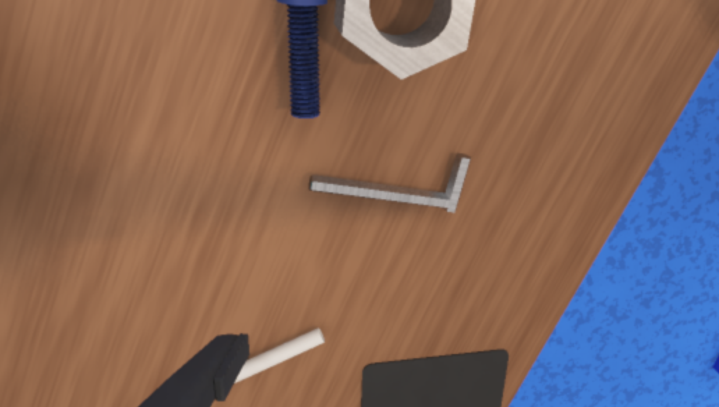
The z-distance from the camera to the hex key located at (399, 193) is 19 centimetres.
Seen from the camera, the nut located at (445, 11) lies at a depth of 16 centimetres.
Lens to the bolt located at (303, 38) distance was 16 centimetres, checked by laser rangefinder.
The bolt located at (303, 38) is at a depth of 16 centimetres.
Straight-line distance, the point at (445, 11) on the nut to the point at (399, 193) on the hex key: 5 centimetres.
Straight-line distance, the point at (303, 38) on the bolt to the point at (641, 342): 17 centimetres.
